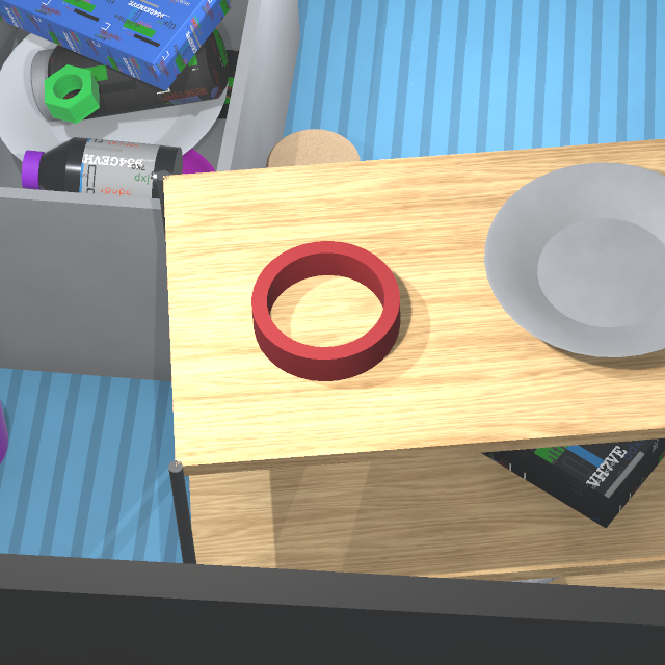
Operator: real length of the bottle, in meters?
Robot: 0.12
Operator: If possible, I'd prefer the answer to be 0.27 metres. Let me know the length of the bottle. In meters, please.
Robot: 0.12
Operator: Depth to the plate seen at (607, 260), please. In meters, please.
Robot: 1.71
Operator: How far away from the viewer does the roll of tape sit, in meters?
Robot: 1.7
